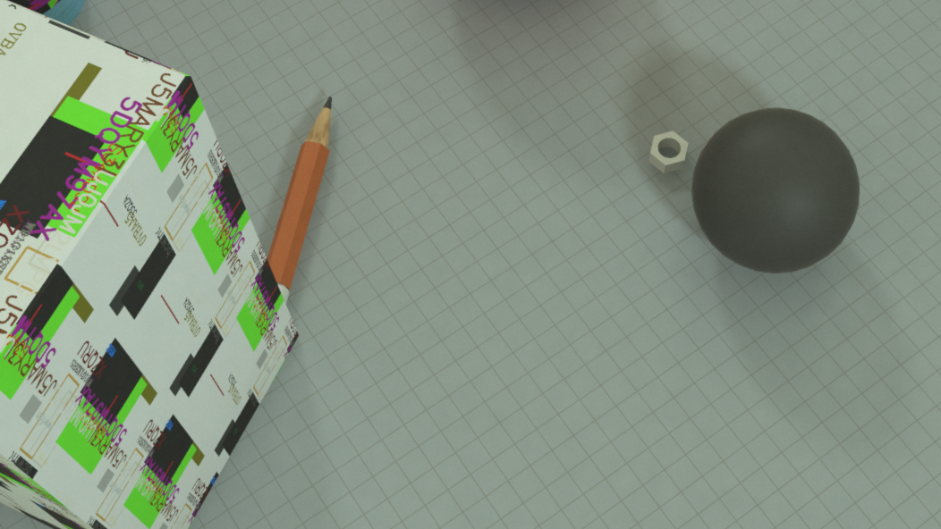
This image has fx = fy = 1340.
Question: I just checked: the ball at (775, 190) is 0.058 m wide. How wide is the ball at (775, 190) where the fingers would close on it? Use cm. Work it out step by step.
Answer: Actual size: about 5.8 cm (from the question)
So the width is 5.8 cm.
